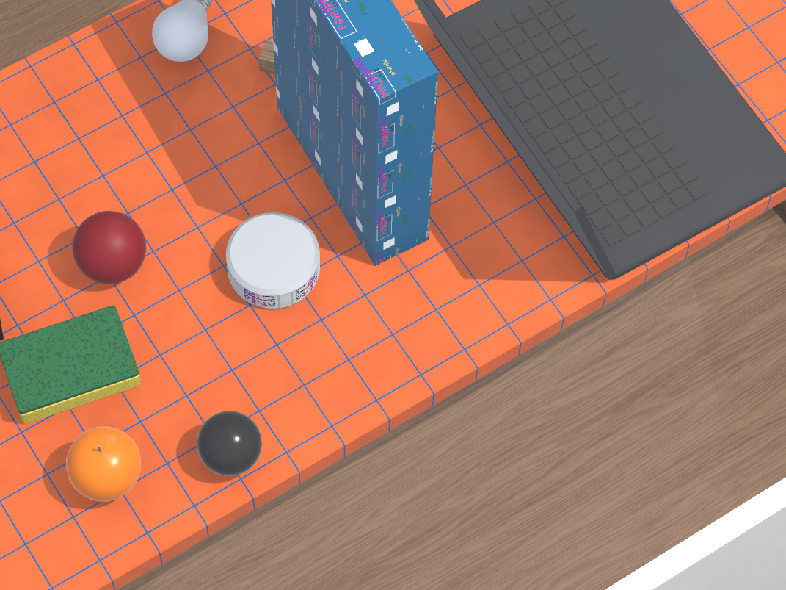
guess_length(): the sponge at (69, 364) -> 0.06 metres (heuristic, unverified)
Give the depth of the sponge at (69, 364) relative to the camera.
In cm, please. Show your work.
Actual size ≈ 11.1 cm
Endpoints: (9, 384), (128, 344)
Size in pixels = √((128 − 9)² + (384 − 344)²) = 126 px
Focal length ≈ 2380 px
Depth = focal length × actual size ÷ size in pixels = 2380 × 11.1 ÷ 126 = 209.7 cm
